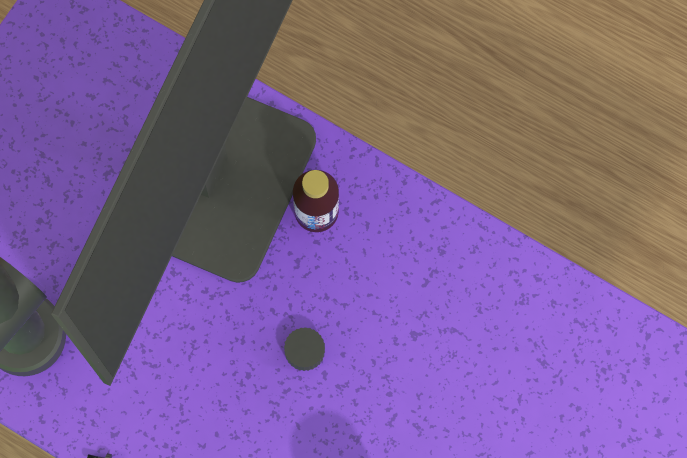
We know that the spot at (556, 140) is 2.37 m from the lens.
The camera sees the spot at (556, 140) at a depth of 2.37 m.
